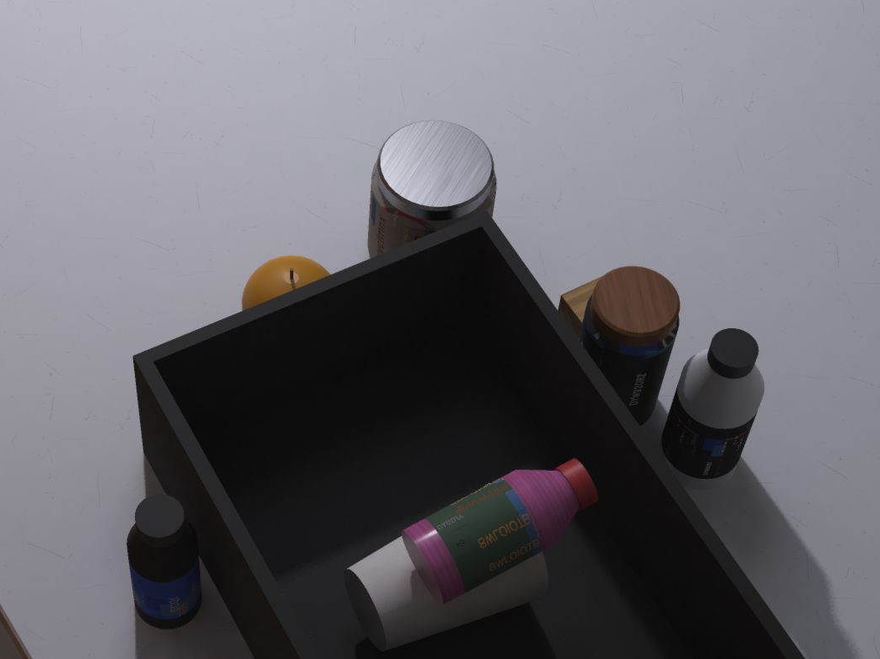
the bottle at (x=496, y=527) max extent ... 12 centimetres.
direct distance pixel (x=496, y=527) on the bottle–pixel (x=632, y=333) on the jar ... 17 centimetres.
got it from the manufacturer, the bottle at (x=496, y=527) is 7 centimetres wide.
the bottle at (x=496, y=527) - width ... 7 centimetres.
